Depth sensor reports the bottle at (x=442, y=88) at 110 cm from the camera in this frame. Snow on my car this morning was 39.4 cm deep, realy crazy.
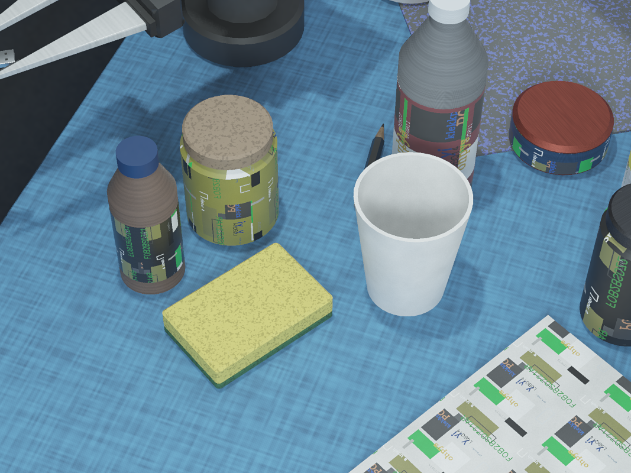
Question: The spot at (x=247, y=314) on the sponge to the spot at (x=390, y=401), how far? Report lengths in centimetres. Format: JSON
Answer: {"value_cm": 13.3}

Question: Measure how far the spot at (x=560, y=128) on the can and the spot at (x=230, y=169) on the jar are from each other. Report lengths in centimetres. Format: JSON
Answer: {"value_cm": 30.9}

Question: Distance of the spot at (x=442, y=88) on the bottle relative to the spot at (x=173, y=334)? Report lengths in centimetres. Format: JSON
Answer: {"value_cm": 29}

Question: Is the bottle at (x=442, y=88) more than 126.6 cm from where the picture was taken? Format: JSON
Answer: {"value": false}

